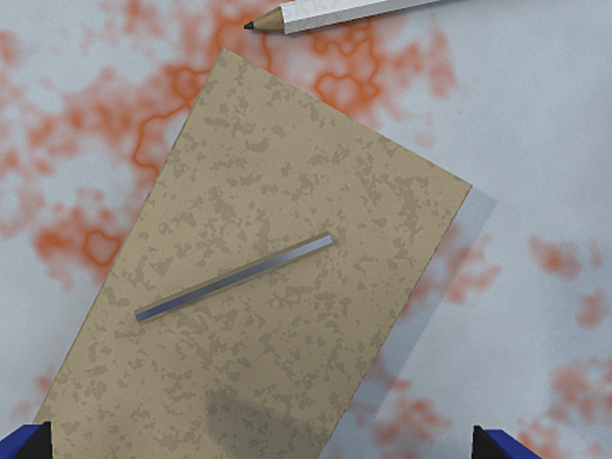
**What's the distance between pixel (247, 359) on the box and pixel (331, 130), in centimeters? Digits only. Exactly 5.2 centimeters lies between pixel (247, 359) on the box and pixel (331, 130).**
5.2

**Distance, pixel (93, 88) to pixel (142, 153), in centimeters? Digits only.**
2

